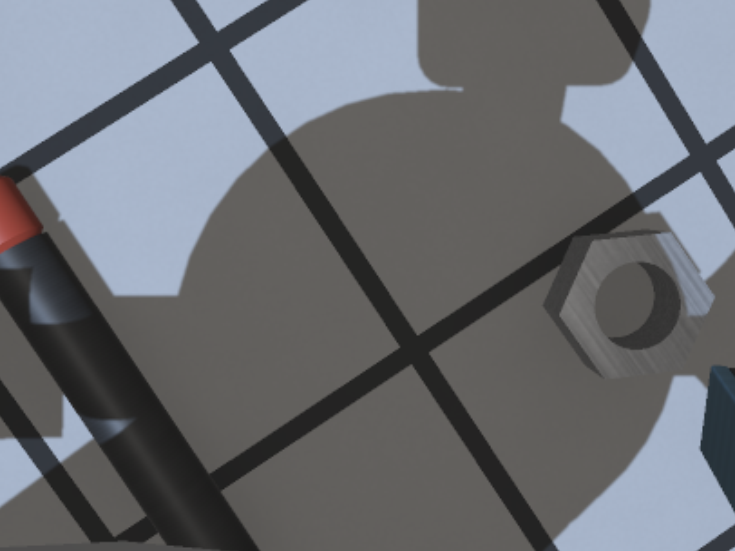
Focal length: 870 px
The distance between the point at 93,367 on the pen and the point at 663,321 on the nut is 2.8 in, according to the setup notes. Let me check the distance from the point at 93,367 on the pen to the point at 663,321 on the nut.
2.8 in
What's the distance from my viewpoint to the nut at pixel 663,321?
4.4 in
